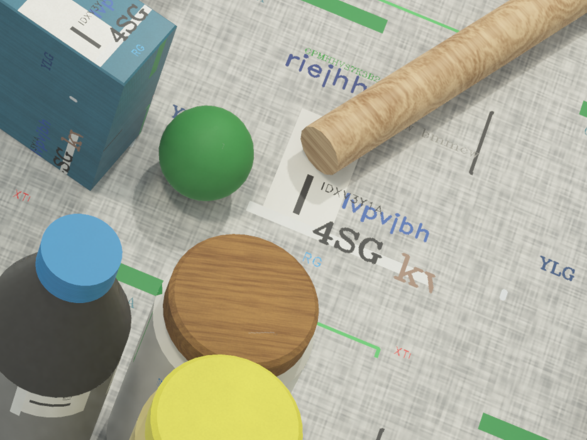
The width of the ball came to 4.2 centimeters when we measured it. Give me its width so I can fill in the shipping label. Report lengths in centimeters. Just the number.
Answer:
4.2
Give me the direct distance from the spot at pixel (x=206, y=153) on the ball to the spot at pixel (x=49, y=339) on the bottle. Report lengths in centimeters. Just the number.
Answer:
19.2
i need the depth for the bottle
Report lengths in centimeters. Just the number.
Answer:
97.1
